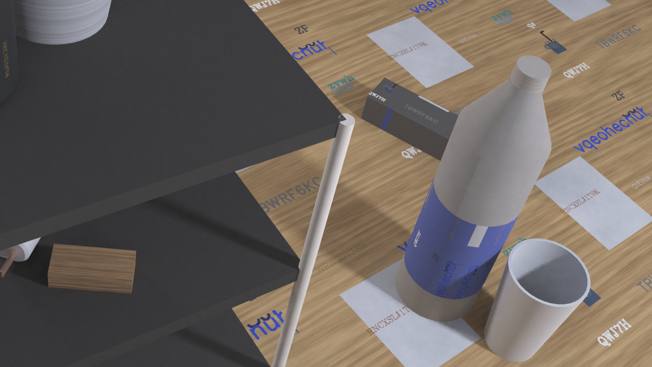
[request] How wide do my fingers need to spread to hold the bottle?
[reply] About 85 mm.
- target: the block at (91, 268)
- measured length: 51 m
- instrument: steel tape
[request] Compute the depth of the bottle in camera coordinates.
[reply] About 845 mm.
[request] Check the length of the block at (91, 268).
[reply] Roughly 51 mm. The 51 m figure must have the wrong number or unit.
